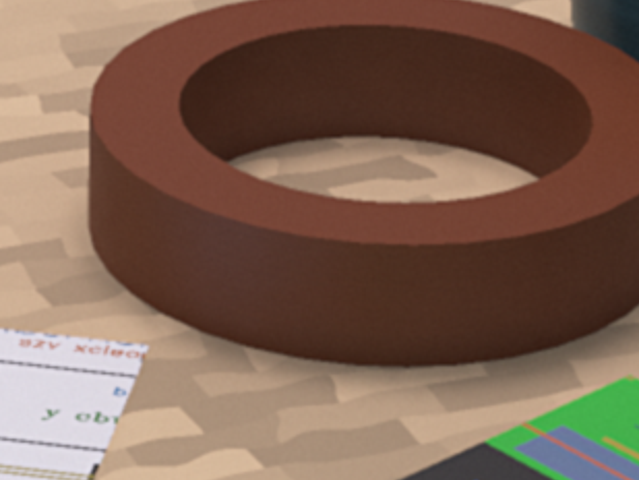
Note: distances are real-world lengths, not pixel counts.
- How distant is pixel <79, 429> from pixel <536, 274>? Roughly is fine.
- 0.09 metres.
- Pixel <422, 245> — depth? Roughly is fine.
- 0.69 metres.
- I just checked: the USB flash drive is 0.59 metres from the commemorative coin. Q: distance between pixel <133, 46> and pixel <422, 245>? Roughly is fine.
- 0.09 metres.
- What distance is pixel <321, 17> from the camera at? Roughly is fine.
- 0.77 metres.
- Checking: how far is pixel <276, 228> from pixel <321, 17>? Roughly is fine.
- 0.09 metres.
